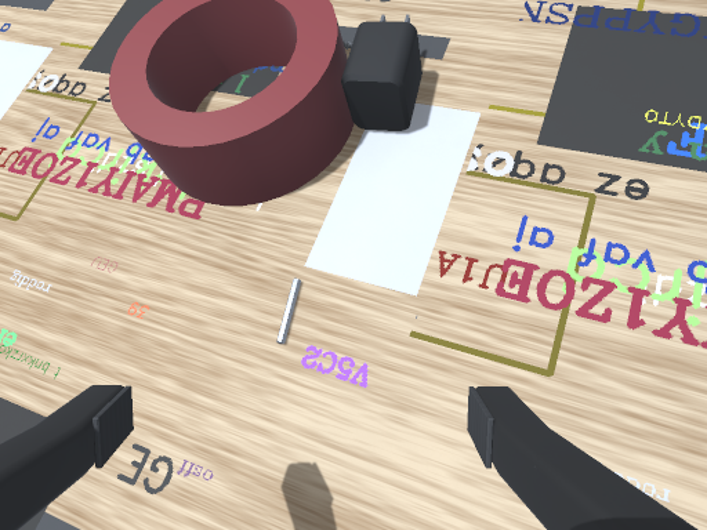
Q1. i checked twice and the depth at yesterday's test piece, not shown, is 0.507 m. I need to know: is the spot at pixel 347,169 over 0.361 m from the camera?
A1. Nope.

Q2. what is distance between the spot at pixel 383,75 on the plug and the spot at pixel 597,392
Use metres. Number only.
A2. 0.16

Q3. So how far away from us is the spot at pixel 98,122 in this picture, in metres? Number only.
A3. 0.337

